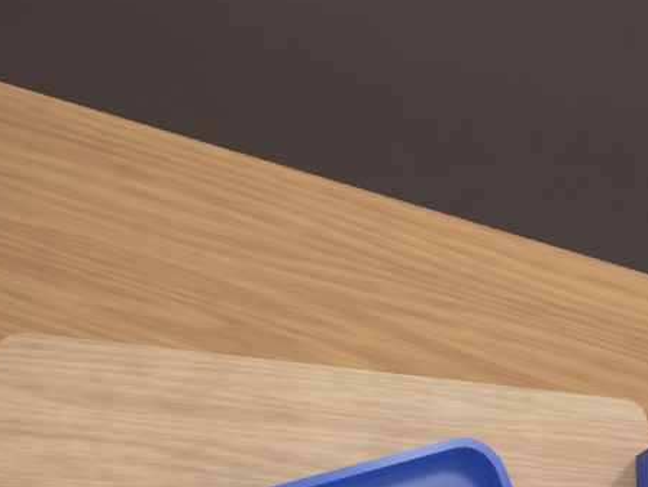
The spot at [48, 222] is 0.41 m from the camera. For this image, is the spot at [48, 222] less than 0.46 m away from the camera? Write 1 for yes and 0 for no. 1
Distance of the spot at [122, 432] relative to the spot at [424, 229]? It comes to 0.199 m.
